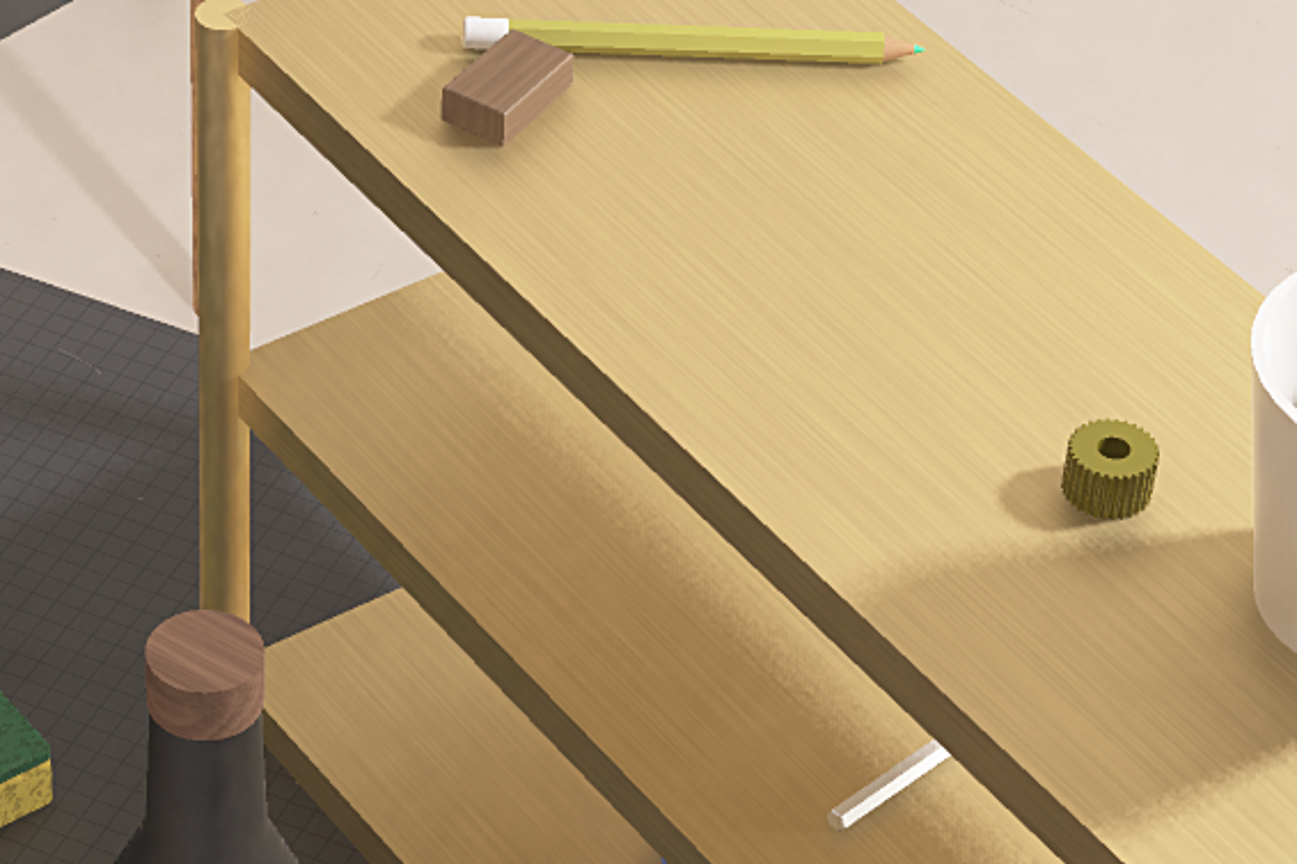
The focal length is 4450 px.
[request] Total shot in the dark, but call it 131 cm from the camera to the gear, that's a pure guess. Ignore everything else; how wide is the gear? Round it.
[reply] 2 cm.
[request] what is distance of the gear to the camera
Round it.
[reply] 117 cm.
